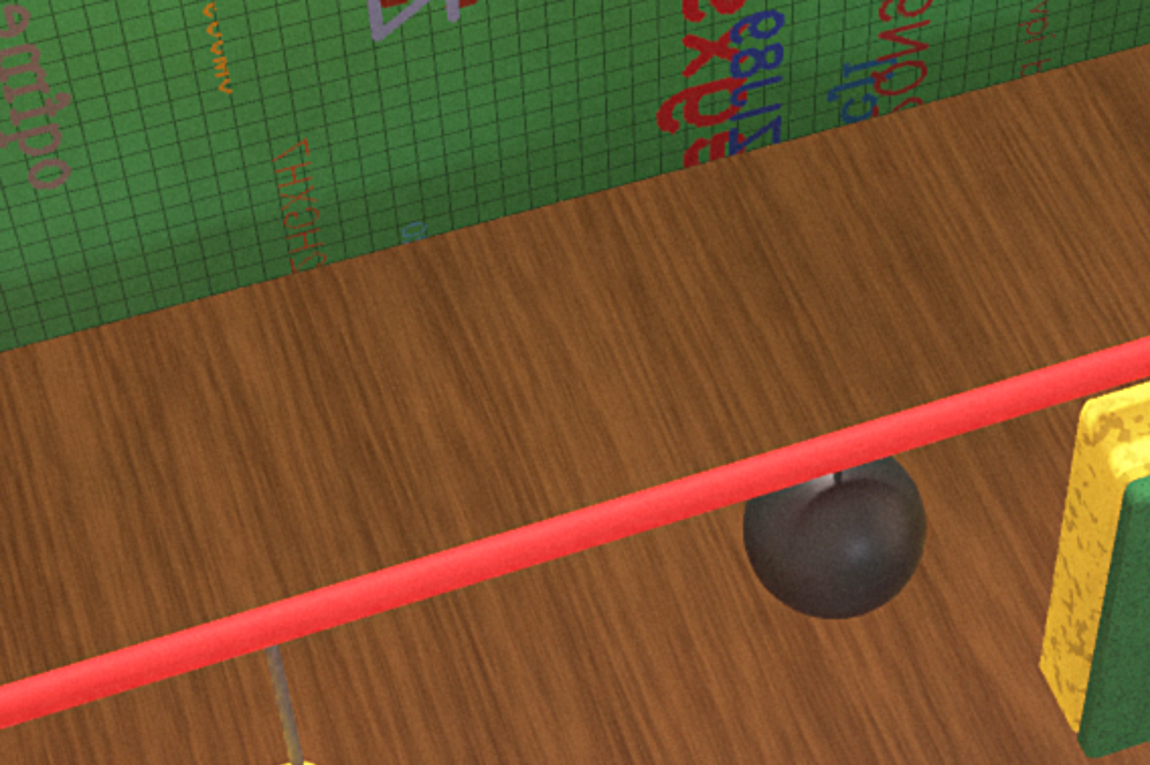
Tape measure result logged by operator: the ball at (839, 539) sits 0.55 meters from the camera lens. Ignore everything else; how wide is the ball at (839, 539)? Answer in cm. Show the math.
Distance = 55.0 cm (your figure)
Edges: (756, 572), (924, 520)
Size in the image = √((924 − 756)² + (572 − 520)²) = 176 px
Focal length ≈ 2900 px
Actual size = distance × size in the image ÷ focal length = 55.0 × 176 ÷ 2900 = 3.3 cm
